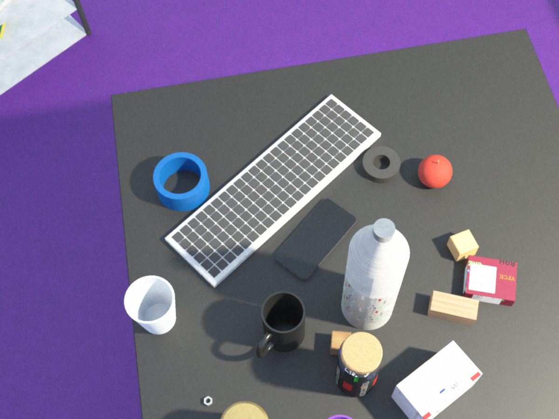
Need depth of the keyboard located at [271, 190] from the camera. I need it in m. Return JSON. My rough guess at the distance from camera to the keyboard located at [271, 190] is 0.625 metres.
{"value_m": 1.413}
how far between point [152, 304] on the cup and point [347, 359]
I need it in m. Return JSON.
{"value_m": 0.379}
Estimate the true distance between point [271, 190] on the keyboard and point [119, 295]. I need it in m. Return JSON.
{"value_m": 1.019}
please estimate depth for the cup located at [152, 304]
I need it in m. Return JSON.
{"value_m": 1.327}
